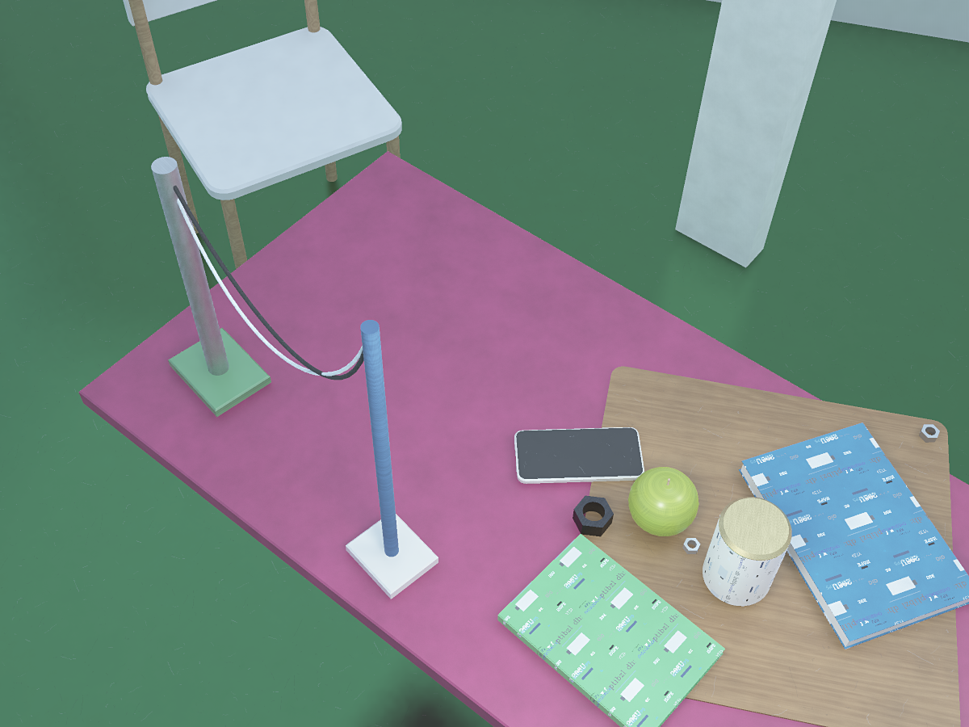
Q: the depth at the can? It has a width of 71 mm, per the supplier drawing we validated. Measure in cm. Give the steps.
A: Real span = 7.1 cm, as given
Endpoints: (711, 539), (780, 563)
Span in pixels = sqrt((780 - 711)**2 + (563 - 539)**2) = 73 px
Focal length ~ 1160 px
Distance from the camera = focal length * real span / span in pixels = 1160 * 7.1 / 73 = 112.8 cm
